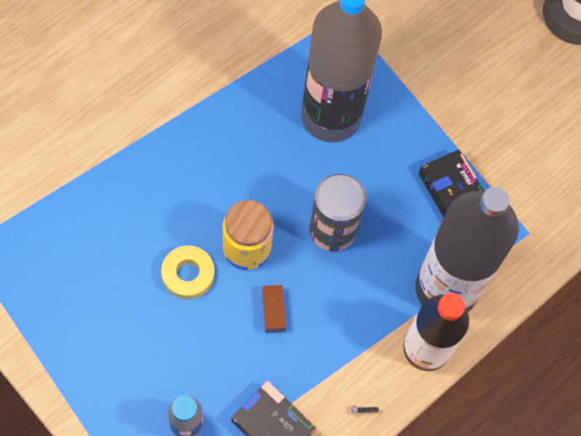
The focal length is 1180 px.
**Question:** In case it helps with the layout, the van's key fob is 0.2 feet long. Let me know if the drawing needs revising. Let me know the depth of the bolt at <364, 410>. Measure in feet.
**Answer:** 5 feet

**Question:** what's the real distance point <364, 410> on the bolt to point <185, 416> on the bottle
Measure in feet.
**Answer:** 0.8 feet

